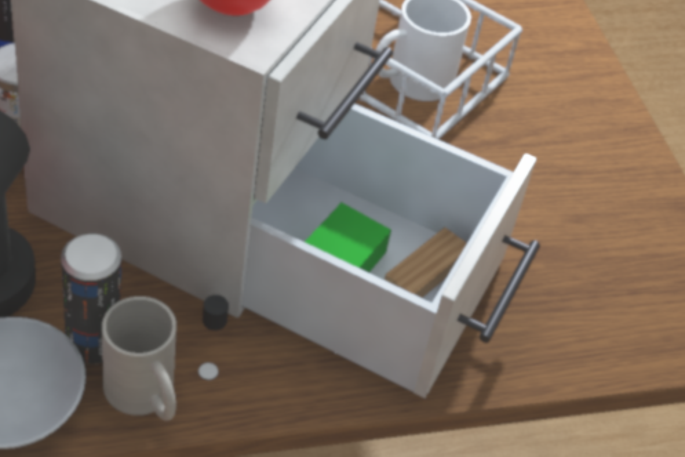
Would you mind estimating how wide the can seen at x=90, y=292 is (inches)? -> 2 inches
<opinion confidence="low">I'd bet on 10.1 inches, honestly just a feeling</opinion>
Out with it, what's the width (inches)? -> 2 inches
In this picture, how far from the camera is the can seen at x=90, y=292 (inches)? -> 43 inches
